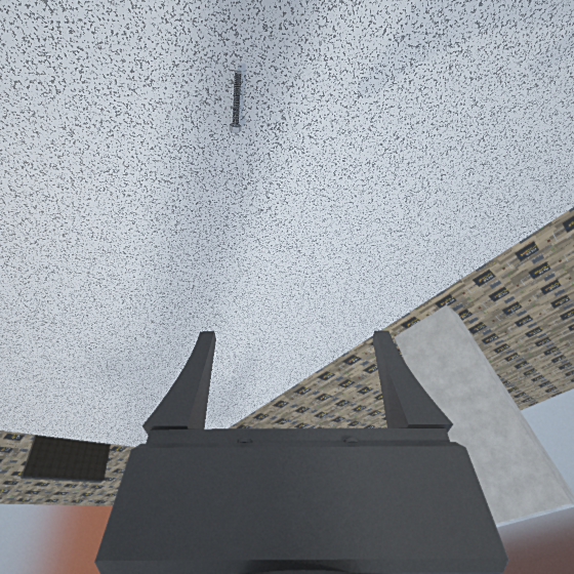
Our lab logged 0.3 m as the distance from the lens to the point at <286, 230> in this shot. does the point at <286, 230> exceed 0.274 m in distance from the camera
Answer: Yep
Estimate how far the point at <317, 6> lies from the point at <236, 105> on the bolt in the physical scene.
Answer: Approx. 0.069 m
